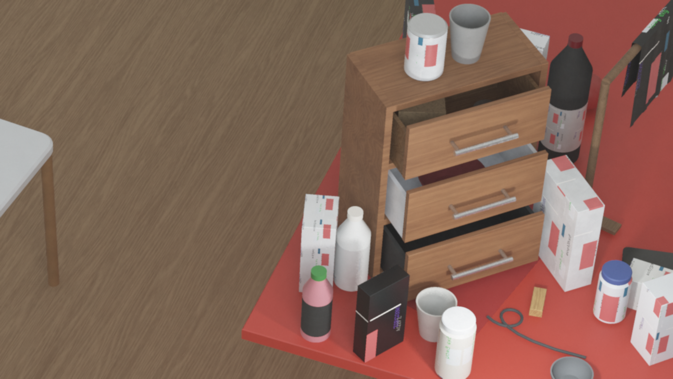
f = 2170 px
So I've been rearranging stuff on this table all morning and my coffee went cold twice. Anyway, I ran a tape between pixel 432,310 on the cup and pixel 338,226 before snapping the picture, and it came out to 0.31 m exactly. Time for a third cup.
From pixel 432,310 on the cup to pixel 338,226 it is 0.31 m.
